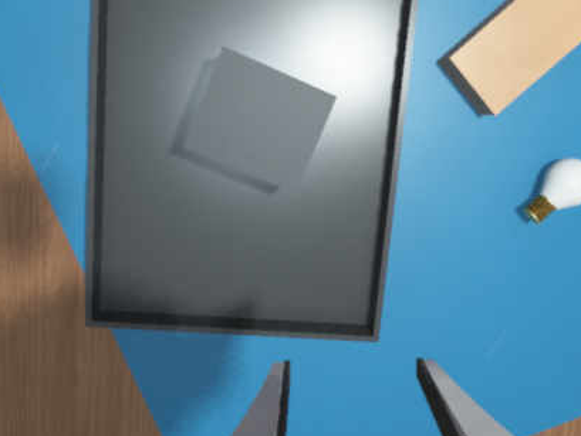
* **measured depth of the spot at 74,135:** 35.1 centimetres
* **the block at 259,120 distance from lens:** 29.5 centimetres
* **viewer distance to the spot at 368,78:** 34.9 centimetres
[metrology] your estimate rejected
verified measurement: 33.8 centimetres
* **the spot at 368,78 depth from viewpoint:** 33.8 centimetres
